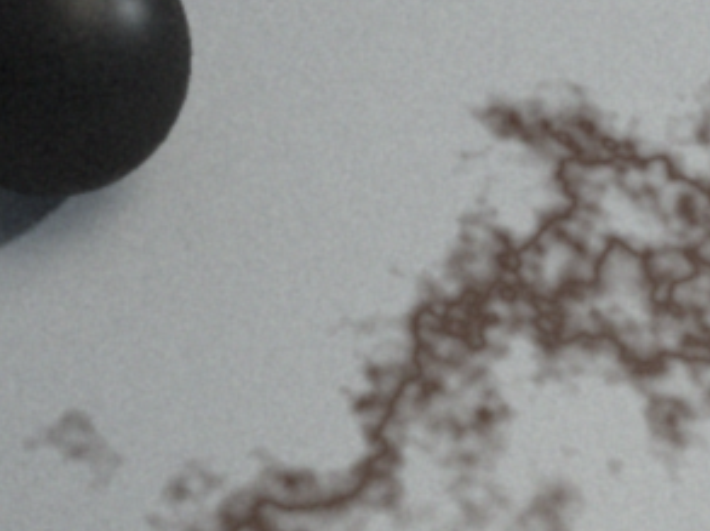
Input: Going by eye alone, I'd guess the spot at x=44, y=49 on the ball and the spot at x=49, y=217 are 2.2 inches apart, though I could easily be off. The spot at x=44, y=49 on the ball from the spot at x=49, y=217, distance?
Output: In the real scene, the spot at x=44, y=49 on the ball and the spot at x=49, y=217 are separated by 2 inches, point to point.
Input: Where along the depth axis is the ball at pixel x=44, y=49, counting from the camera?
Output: The ball at pixel x=44, y=49 has a depth from the camera of 8.4 inches.
